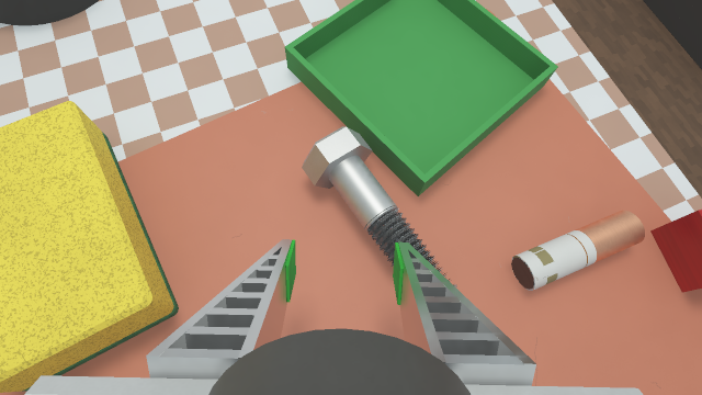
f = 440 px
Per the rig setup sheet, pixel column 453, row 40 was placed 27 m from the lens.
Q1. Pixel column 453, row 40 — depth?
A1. Roughly 27.3 cm. The 27 m figure must have the wrong number or unit.

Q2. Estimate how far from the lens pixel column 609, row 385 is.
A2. The depth is 20.5 cm.

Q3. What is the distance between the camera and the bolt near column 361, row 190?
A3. Estimated at 21 cm.

